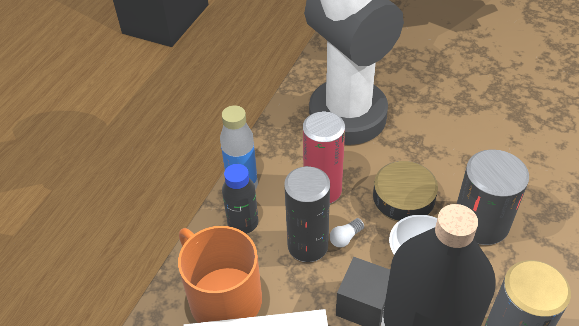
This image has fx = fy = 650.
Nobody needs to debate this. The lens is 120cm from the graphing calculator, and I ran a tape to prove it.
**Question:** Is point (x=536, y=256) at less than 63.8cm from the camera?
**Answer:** No.

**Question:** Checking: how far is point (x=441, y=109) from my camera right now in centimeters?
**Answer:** 101.8

